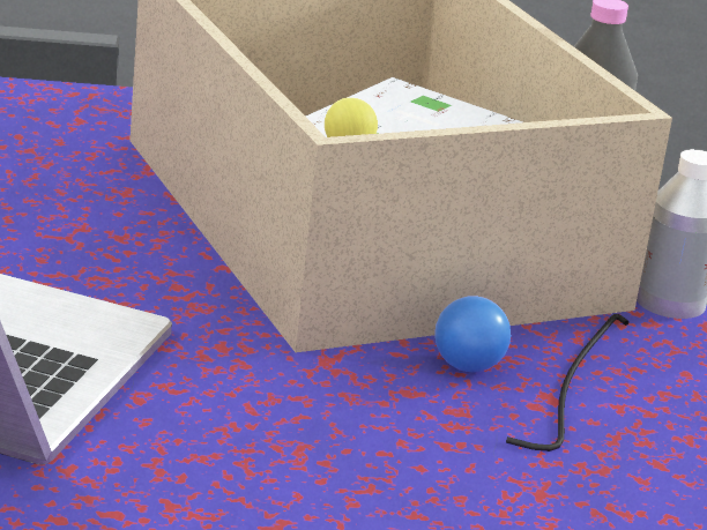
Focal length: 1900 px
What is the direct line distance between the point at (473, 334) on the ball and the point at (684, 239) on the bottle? Roughly 0.22 meters
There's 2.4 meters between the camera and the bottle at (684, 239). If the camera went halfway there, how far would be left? 1.2 meters
